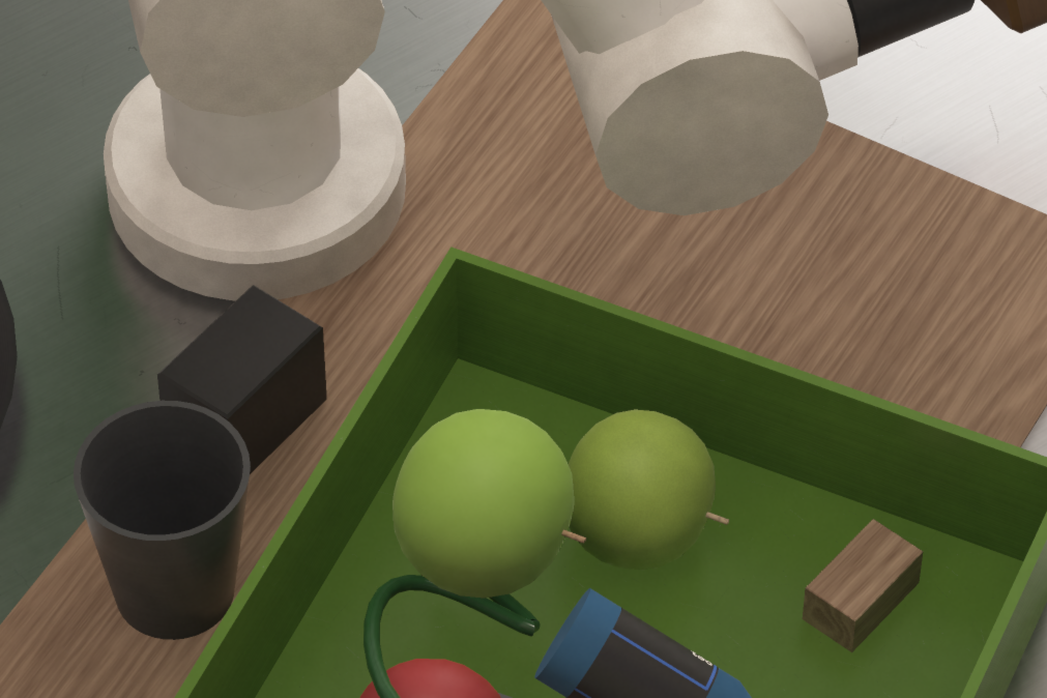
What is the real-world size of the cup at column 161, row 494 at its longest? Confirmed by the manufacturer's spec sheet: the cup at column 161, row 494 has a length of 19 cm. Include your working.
Actual span = 19.0 cm (your figure)
No estimate is needed, so the answer is 19.0 cm.
